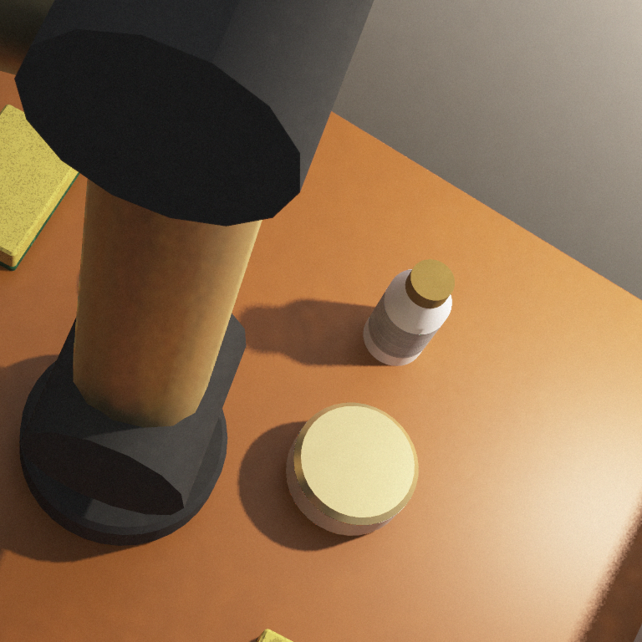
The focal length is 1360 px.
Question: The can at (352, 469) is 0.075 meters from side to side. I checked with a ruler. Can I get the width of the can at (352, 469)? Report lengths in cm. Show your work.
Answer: Physical size ~ 7.5 cm (your figure)
There's nothing to calculate: the width is 7.5 cm.
